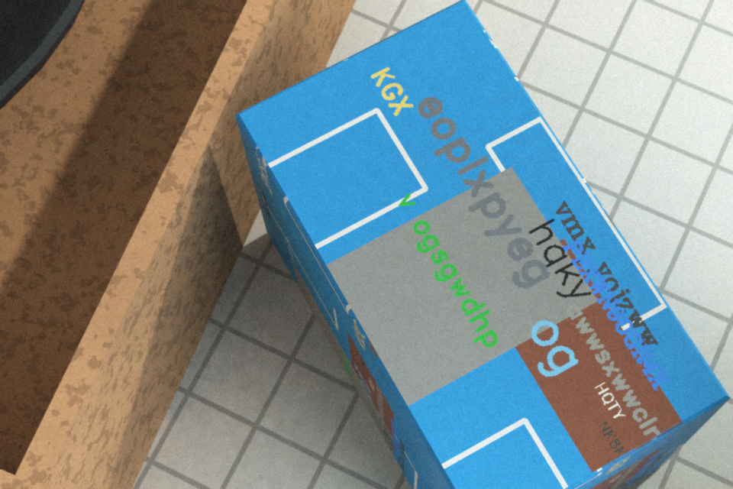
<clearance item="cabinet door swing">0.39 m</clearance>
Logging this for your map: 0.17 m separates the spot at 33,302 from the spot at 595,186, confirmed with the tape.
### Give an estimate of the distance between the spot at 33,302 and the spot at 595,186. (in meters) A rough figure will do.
0.17 m

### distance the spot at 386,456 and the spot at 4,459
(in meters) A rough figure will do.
0.11 m

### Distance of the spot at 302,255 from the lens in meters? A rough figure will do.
0.34 m

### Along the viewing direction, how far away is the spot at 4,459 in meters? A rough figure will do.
0.38 m

